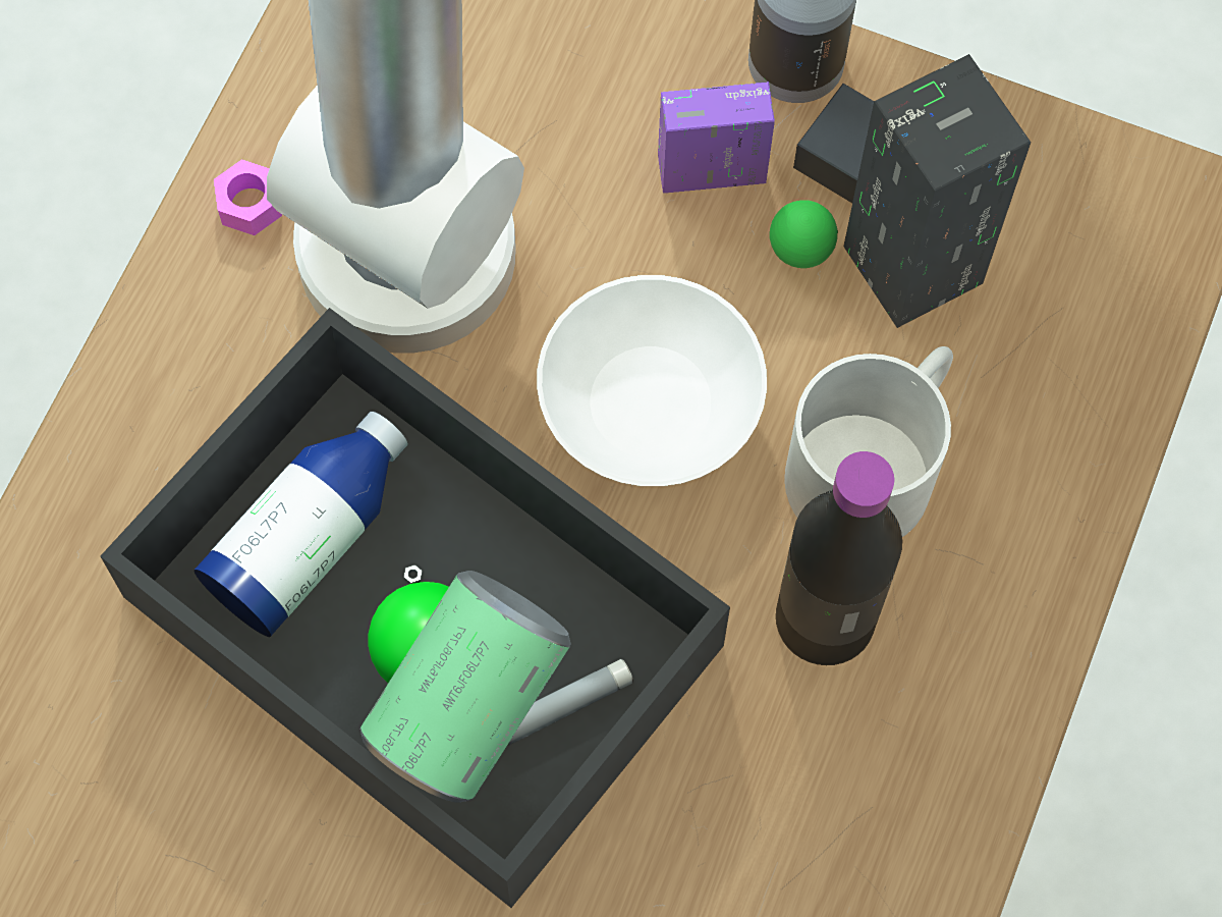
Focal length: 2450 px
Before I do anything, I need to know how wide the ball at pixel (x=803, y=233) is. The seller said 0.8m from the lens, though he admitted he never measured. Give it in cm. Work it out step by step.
Depth: about 152.1 cm
Endpoints: (770, 233), (837, 233)
Size in the image = 837 - 770 = 67 px
True size = depth * size in the image / focal length = 152.1 * 67 / 2450 = 4.2 cm
